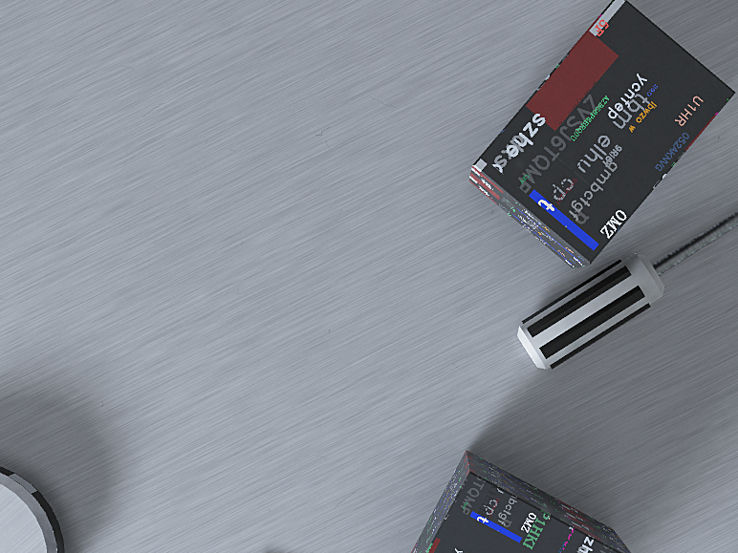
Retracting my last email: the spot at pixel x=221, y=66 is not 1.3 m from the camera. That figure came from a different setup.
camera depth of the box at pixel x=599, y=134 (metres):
1.31
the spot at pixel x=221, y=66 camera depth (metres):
1.48
